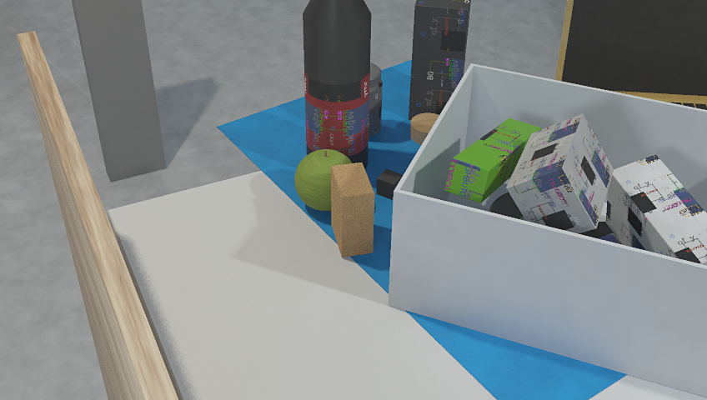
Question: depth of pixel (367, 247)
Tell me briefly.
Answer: The distance from the camera to pixel (367, 247) is 110.5 cm.

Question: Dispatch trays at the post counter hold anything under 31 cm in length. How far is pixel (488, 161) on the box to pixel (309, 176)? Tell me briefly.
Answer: The straight-line distance between pixel (488, 161) on the box and pixel (309, 176) is 26.7 cm.

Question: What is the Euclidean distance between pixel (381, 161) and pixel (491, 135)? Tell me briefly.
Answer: Measured point to point, pixel (381, 161) and pixel (491, 135) are 26 cm apart.

